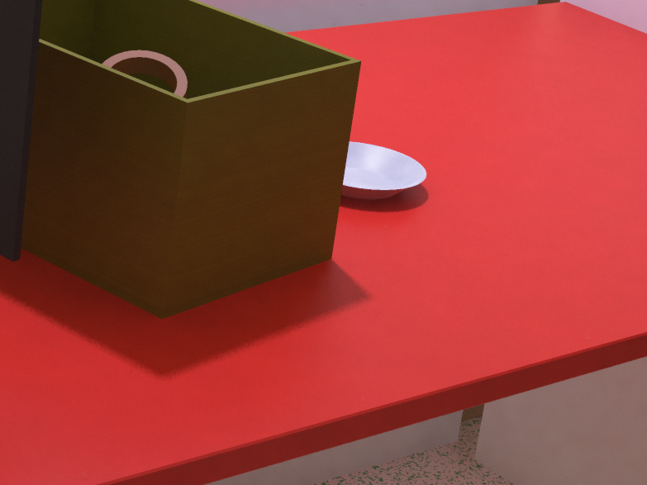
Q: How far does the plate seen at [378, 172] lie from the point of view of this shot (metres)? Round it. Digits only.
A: 2.3
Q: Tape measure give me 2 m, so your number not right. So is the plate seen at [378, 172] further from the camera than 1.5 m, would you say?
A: Yep.
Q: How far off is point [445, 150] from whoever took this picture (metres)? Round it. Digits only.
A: 2.1
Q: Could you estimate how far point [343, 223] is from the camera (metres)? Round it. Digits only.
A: 1.9
